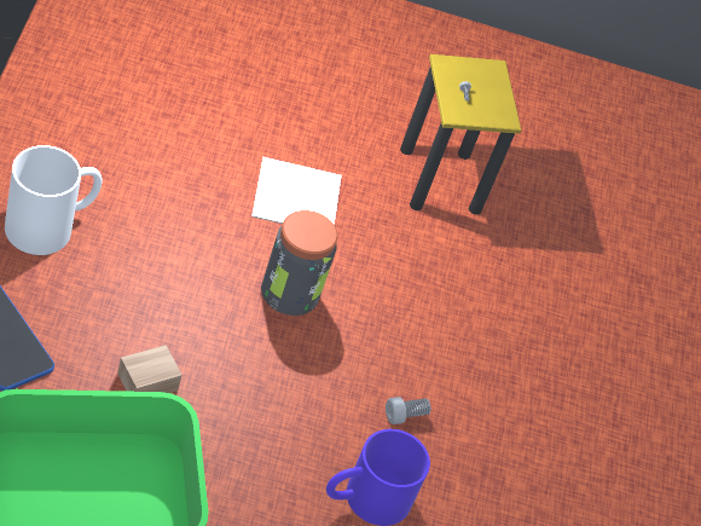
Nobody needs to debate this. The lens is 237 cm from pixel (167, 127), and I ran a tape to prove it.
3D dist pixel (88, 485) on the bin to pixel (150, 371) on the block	16 cm
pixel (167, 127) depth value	237 cm
